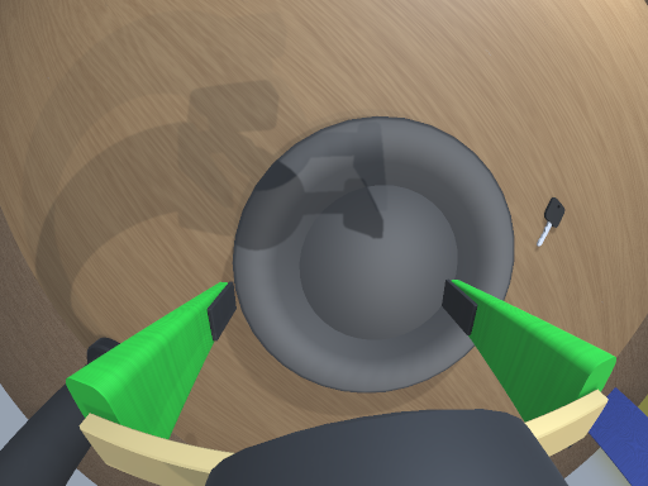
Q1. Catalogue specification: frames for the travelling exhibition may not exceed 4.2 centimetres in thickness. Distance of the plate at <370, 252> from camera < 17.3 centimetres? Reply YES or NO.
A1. NO

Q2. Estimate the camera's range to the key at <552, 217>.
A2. 21.3 centimetres

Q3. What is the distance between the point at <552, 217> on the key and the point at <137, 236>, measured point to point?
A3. 40.7 centimetres

